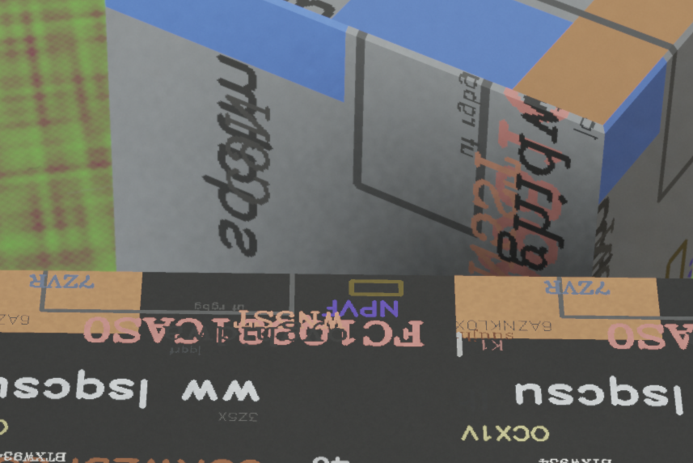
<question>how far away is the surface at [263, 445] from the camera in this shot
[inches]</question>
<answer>15.4 inches or so.</answer>
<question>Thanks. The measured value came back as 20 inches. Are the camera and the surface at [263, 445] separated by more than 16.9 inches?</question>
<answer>Yes.</answer>
